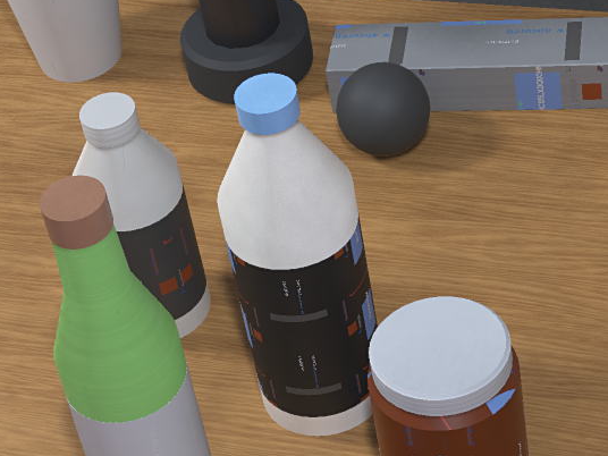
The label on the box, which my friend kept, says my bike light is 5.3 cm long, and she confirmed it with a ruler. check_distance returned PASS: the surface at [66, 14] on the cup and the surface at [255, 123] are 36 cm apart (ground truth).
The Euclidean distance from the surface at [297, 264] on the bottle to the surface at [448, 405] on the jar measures 11 cm.
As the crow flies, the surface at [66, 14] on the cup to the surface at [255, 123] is 36 cm.
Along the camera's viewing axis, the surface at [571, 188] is 117.6 cm out.
